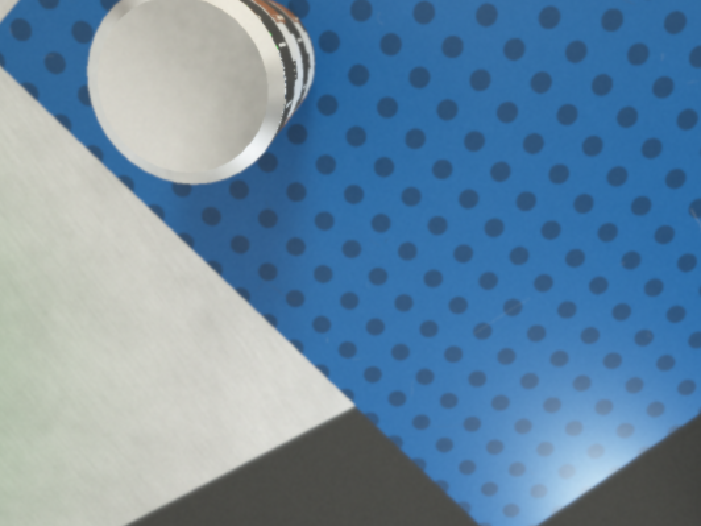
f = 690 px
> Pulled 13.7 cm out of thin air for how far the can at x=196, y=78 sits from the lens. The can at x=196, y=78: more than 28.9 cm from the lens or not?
no
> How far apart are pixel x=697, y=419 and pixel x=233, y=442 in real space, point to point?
about 112.5 cm
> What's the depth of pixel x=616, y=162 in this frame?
about 32.1 cm
